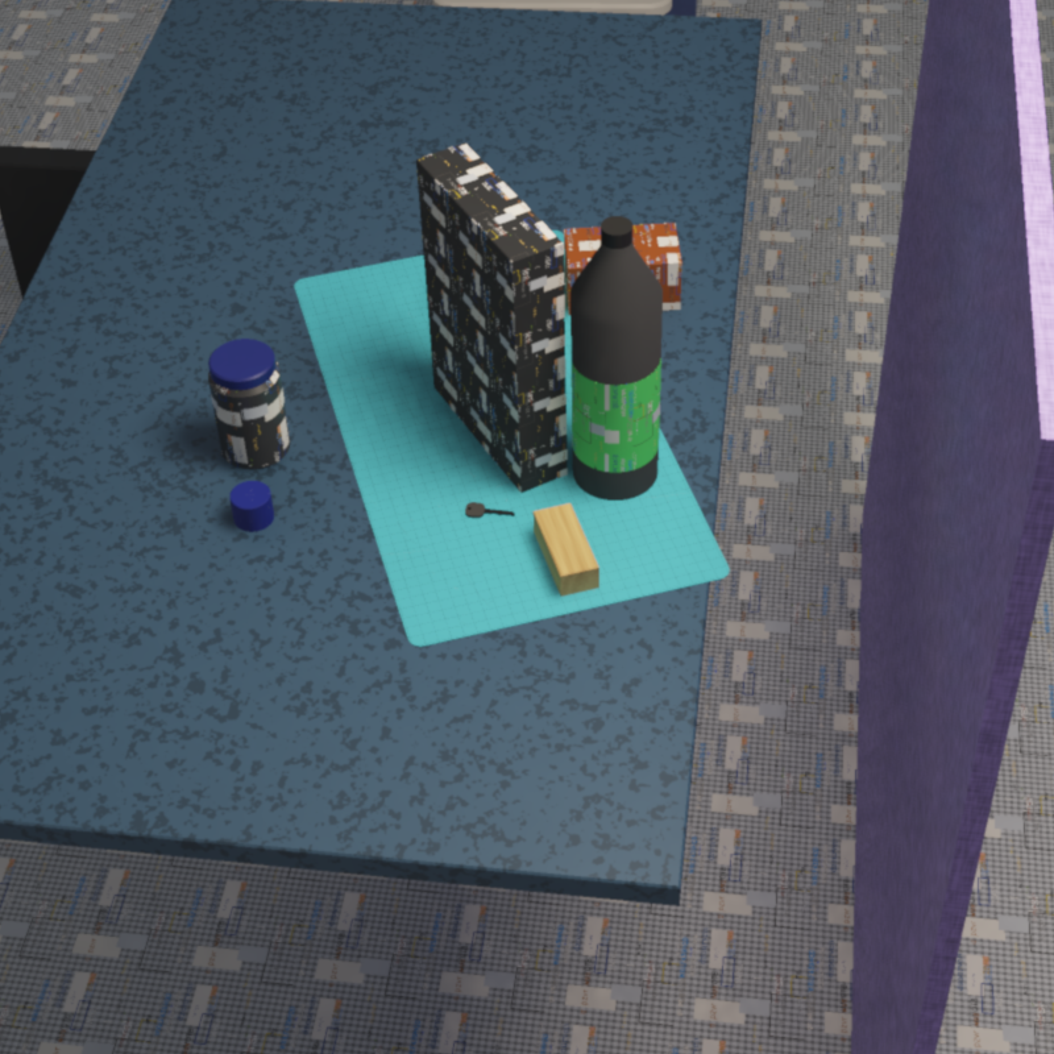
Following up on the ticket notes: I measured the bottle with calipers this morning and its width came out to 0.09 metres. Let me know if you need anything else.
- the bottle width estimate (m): 0.09
